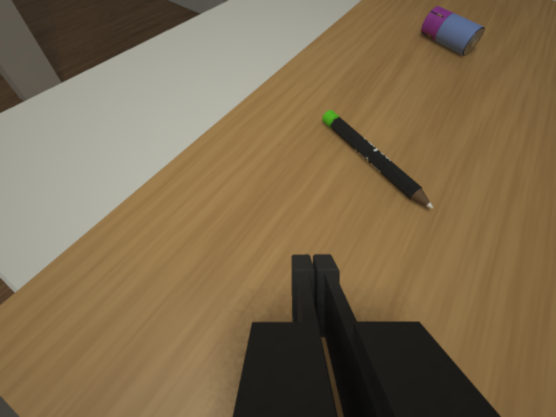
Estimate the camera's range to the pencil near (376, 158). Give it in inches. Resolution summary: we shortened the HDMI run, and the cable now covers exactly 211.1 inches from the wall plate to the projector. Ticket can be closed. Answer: The depth is 7.7 inches.
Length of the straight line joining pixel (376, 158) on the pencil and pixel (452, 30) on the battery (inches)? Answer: I get 7.4 inches.
